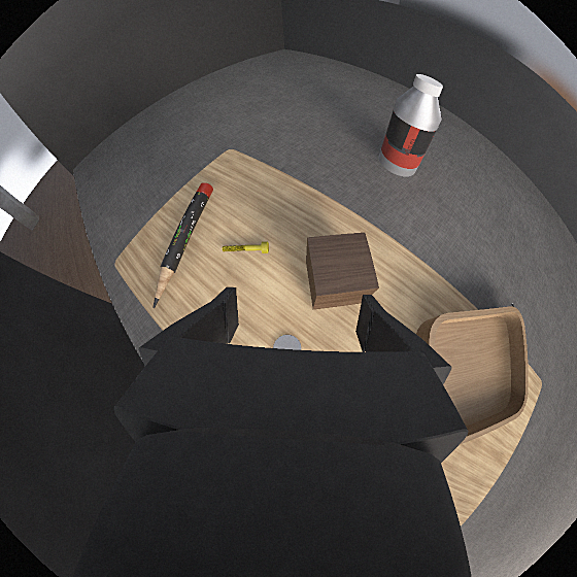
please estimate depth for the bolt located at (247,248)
8.4 in
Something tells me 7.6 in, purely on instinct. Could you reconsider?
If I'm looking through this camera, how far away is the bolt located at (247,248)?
8.4 in
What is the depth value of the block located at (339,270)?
6.4 in
